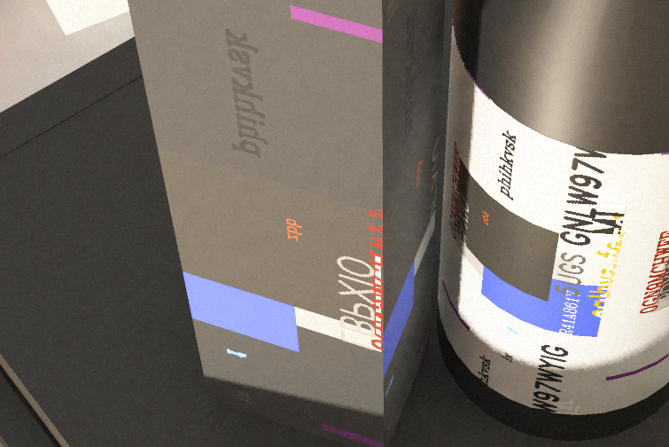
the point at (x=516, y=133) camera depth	30.4 cm
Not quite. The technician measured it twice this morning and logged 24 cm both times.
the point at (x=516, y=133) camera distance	24 cm
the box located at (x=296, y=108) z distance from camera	22.6 cm
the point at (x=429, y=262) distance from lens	29.8 cm
